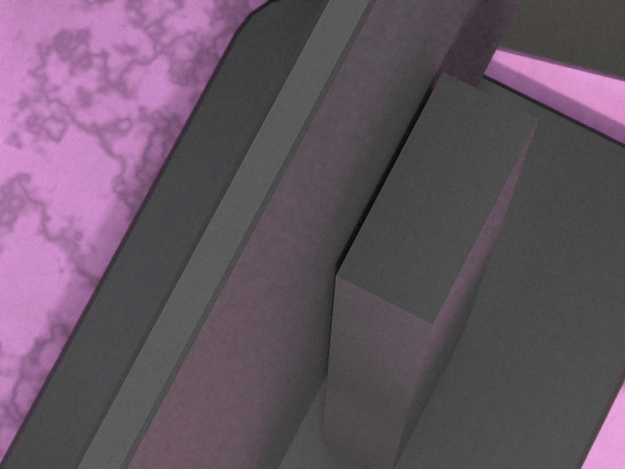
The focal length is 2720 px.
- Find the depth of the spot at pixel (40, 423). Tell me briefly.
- Close to 892 mm.
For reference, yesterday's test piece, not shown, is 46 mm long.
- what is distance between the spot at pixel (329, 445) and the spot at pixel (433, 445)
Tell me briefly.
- Around 34 mm, point to point.
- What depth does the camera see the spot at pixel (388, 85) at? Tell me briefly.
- Roughly 546 mm.
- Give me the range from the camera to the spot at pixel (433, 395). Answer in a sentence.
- It's roughly 895 mm from the lens.
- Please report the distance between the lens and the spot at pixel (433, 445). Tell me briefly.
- Close to 891 mm.
